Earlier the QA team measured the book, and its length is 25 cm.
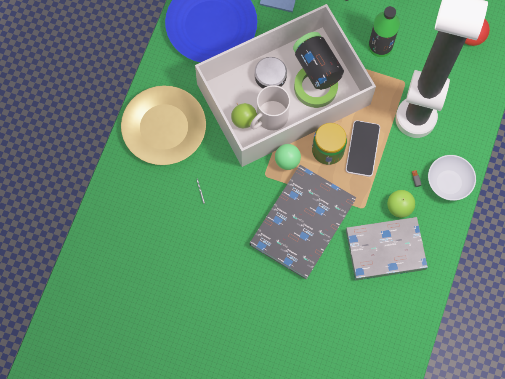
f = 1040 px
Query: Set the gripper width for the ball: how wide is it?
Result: 7 cm
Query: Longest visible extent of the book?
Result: 25 cm
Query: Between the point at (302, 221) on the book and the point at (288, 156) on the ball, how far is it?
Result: 17 cm
